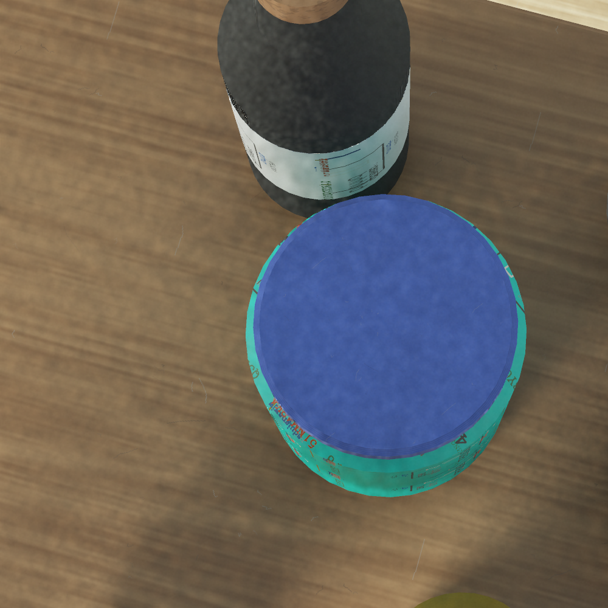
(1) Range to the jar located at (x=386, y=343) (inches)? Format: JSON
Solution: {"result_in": 27}
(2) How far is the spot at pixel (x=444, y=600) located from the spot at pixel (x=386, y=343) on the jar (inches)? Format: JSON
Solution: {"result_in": 3}
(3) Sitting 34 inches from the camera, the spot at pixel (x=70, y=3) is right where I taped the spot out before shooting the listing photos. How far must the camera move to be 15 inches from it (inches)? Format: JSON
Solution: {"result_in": 19}
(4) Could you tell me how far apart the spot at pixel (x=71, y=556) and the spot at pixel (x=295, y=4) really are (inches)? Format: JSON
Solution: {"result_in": 11}
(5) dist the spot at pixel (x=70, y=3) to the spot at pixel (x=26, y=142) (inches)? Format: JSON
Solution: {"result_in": 2}
